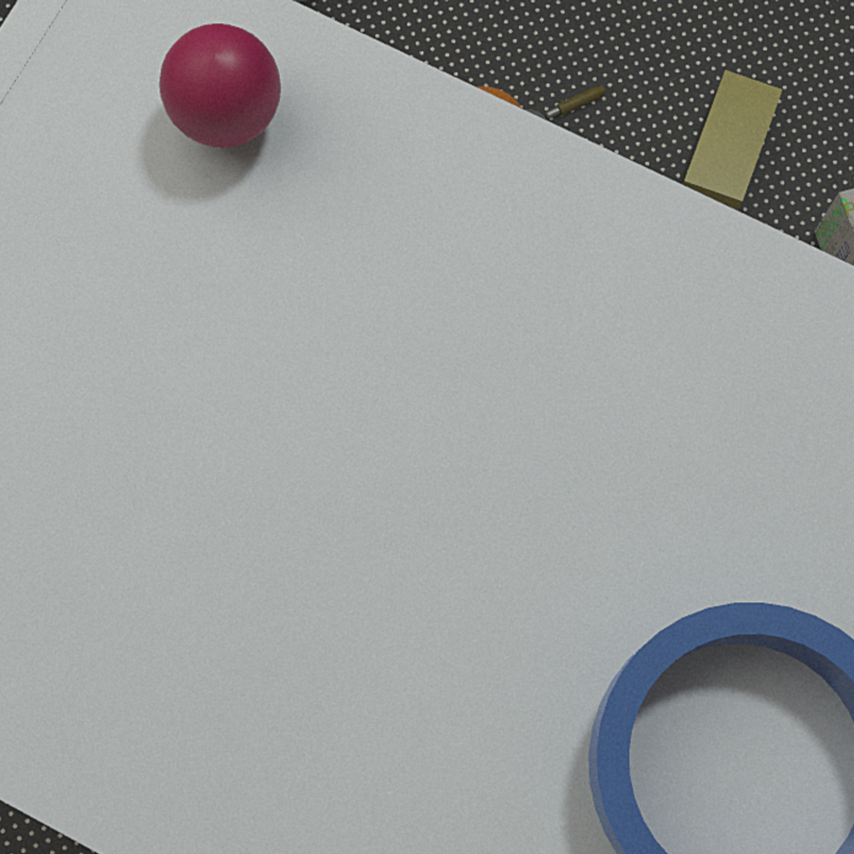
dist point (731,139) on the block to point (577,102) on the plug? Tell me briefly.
Around 125 mm.
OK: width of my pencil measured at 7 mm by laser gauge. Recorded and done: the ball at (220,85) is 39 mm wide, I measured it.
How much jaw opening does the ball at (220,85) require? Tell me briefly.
39 mm wide.
